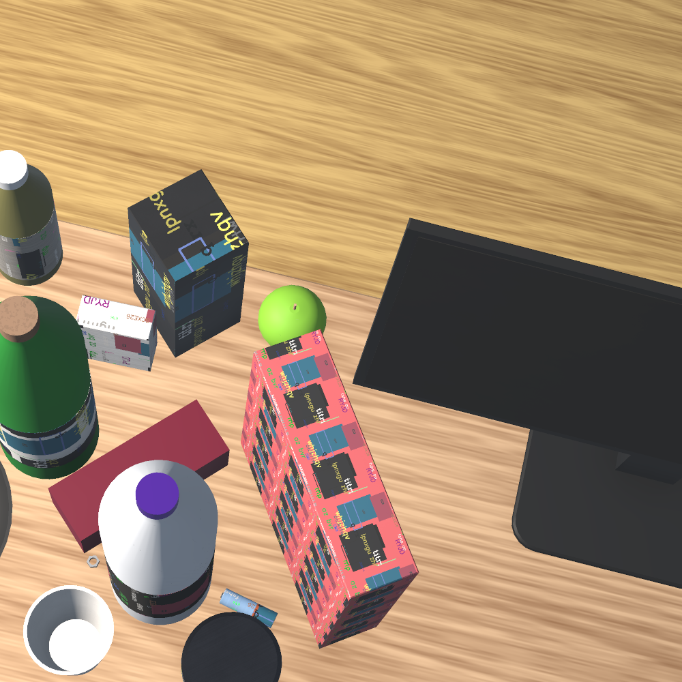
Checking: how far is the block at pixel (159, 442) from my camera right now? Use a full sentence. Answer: The depth of the block at pixel (159, 442) is 138.5 centimetres.
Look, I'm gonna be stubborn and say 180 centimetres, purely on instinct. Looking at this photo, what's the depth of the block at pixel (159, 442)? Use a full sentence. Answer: The camera is separated from the block at pixel (159, 442) by 138.5 centimetres.
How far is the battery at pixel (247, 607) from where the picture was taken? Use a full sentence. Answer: The battery at pixel (247, 607) sits 138.7 centimetres from the camera.
